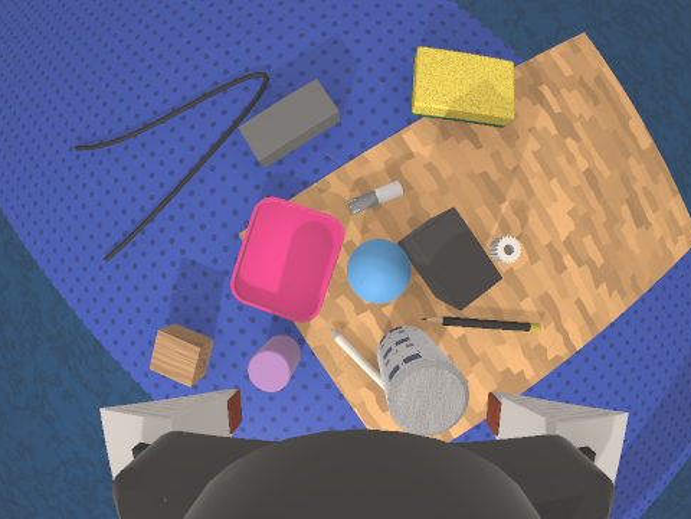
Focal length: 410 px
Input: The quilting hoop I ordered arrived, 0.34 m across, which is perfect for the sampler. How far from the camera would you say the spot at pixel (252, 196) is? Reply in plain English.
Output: About 0.38 m.
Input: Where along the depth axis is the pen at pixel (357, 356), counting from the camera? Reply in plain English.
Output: Approximately 0.37 m.
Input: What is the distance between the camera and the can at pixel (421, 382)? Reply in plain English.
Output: Estimated at 0.24 m.
